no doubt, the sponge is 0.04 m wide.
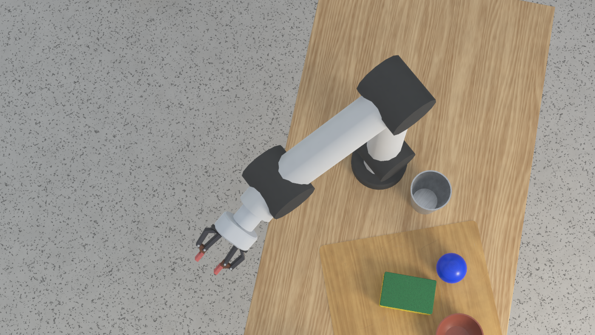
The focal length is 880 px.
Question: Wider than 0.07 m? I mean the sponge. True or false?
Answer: False.

